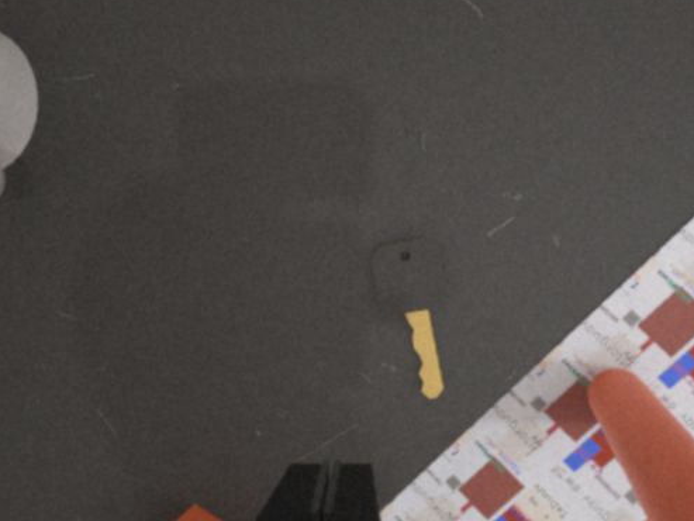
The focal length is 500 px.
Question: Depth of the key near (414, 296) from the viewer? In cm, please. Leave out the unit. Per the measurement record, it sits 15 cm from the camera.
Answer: 15

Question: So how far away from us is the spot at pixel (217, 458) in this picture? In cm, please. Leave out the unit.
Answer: 18

